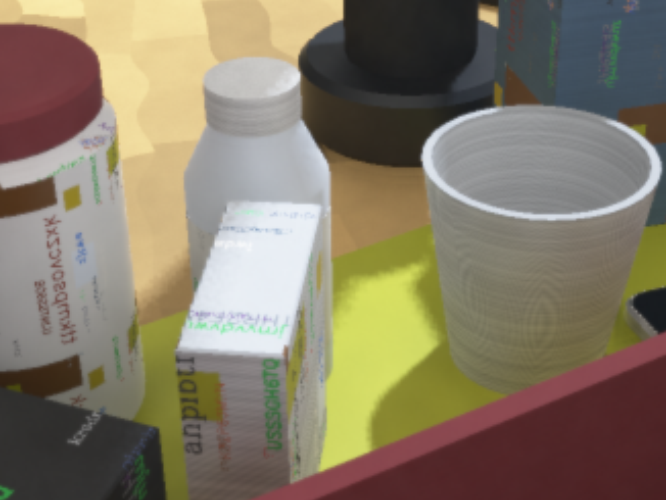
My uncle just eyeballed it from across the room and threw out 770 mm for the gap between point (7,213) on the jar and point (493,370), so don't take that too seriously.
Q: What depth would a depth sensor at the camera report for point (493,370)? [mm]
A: about 449 mm
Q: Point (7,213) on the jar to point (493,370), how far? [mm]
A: about 173 mm
